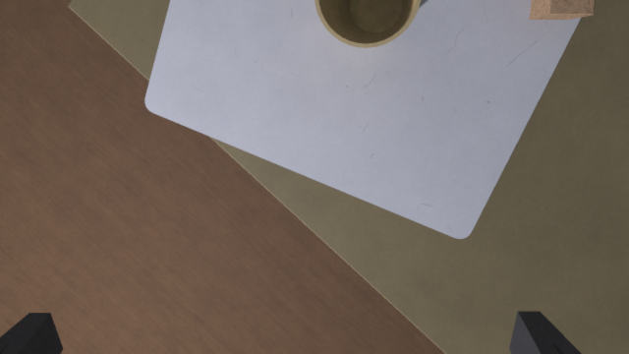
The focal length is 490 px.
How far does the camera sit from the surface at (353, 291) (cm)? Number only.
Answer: 128.5
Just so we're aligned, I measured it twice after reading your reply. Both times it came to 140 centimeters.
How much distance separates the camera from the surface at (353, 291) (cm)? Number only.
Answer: 140
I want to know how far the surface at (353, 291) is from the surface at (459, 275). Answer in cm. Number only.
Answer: 88
